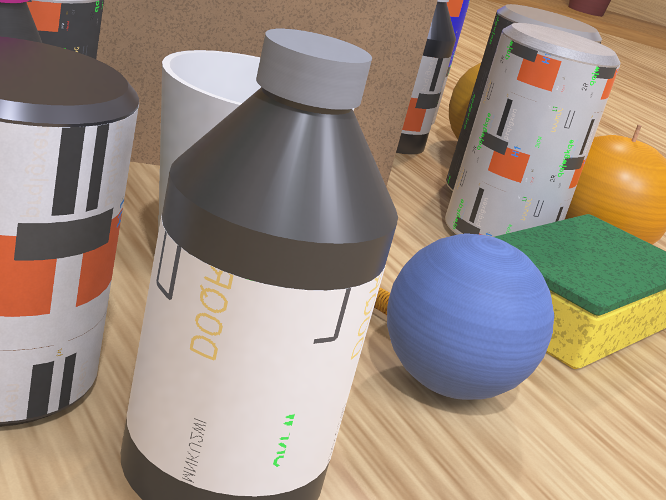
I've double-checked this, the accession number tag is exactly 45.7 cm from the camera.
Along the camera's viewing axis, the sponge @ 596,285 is 44.3 cm out.
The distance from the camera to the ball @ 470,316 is 35.4 cm.
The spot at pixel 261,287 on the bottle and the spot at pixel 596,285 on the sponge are 23.6 cm apart.
